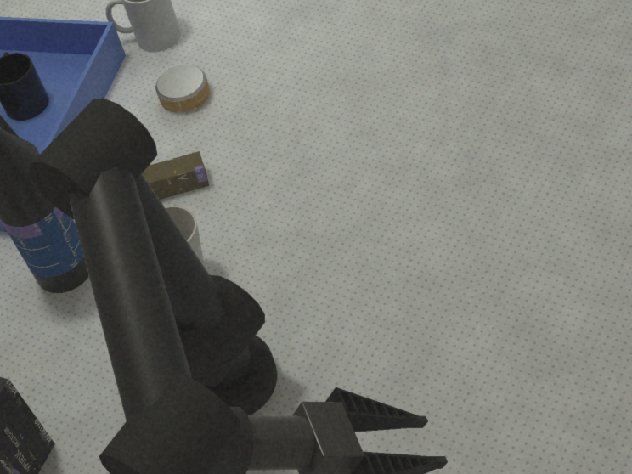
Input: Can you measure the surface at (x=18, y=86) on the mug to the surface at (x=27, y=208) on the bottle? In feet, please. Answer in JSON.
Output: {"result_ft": 1.3}
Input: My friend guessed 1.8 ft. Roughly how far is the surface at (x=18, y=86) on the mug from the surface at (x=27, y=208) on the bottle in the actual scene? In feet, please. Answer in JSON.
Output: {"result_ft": 1.3}
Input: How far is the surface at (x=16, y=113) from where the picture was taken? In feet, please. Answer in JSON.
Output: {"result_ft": 5.9}
